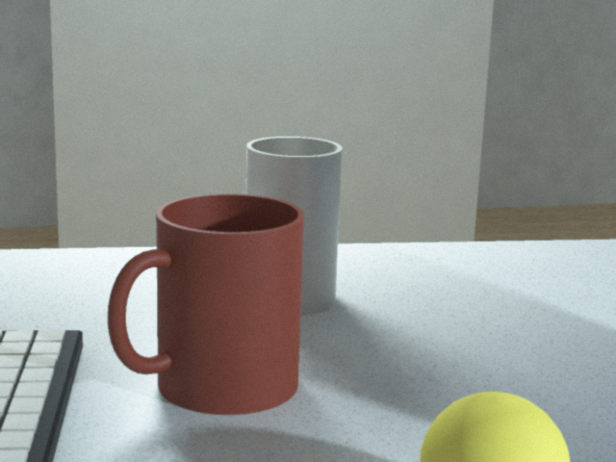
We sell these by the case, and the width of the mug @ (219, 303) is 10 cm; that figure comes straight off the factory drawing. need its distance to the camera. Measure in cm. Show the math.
Physical size ~ 10.0 cm (your figure)
Endpoints: (109, 300), (301, 306)
Size in pixels = sqrt((301 - 109)**2 + (306 - 300)**2) = 192 px
Focal length ~ 1070 px
Distance = focal length * physical size / size in pixels = 1070 * 10.0 / 192 = 55.7 cm
